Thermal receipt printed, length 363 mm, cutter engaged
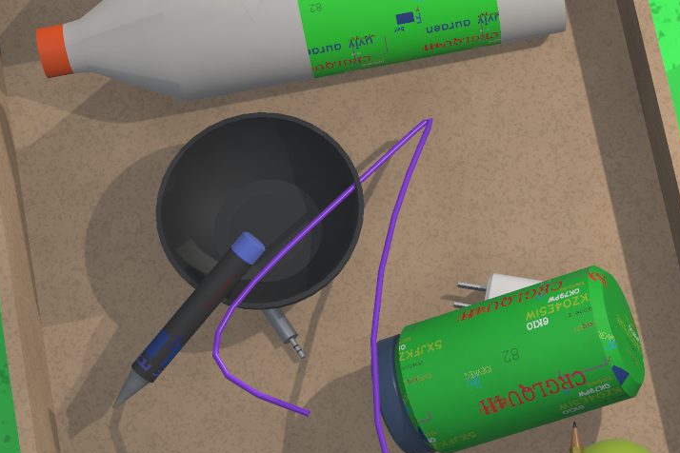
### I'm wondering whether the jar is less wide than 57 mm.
No

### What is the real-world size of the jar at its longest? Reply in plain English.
Around 150 mm long.

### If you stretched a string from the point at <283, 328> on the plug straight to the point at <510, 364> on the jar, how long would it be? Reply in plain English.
Straight line: 167 mm.

